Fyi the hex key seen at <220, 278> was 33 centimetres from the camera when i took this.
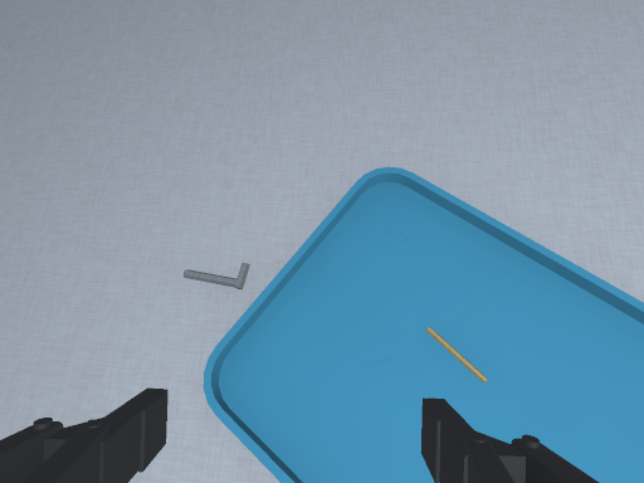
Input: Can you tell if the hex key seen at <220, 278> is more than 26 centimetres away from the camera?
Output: yes
